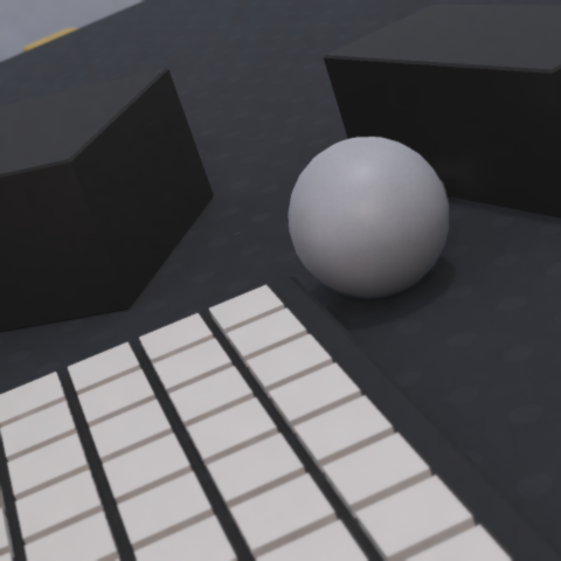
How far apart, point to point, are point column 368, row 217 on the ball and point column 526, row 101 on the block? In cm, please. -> ~6 cm
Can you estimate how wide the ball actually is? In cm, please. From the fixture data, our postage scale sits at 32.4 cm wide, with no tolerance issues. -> ~4.2 cm
